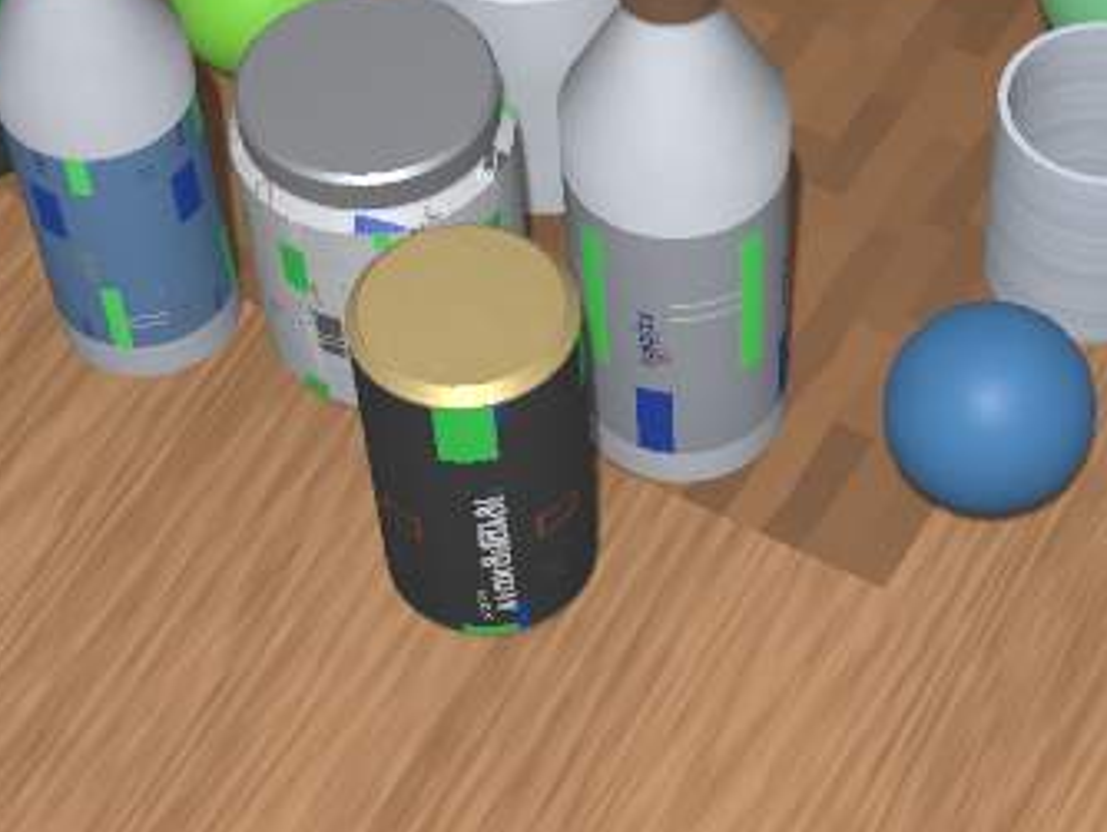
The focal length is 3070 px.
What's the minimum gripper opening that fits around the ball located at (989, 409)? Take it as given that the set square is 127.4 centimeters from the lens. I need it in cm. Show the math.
Depth ≈ 93.6 cm
Edges: (883, 409), (1095, 409)
Size in pixels = 1095 - 883 = 212 px
Real size = depth · size in pixels / focal length = 93.6 · 212 / 3070 = 6.5 cm
